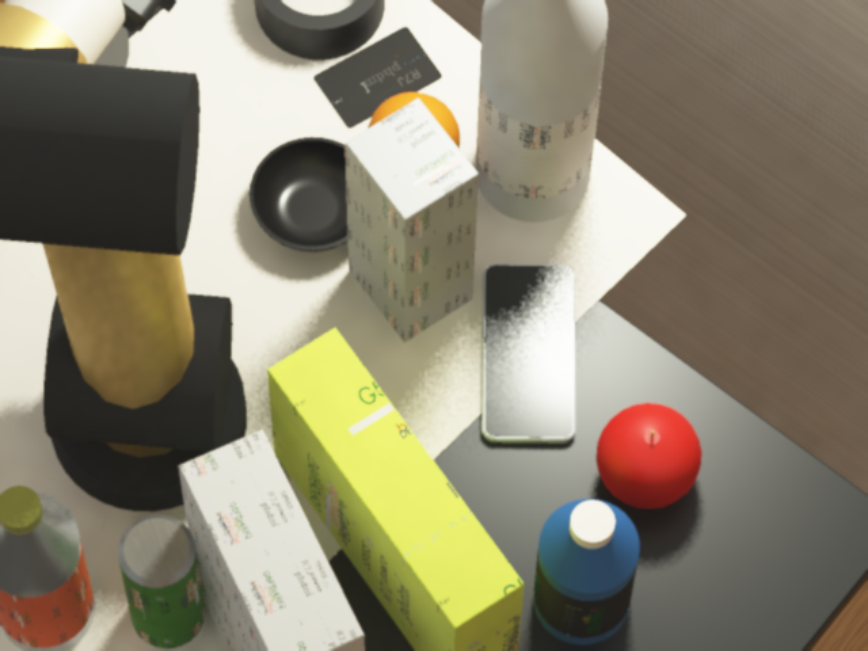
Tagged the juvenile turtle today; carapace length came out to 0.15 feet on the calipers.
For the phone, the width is 0.2 feet.
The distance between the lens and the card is 8.6 feet.
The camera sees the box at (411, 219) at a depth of 7.7 feet.
